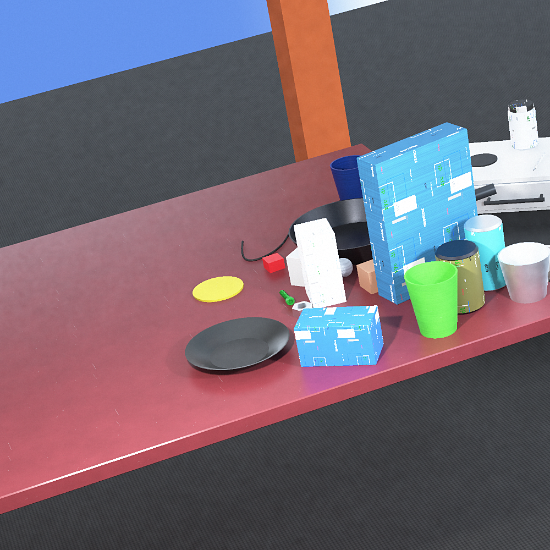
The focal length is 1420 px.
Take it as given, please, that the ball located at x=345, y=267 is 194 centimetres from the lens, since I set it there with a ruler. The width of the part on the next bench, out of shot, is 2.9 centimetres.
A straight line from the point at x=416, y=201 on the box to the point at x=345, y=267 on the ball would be 17 centimetres long.
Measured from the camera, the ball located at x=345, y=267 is 194 centimetres away.
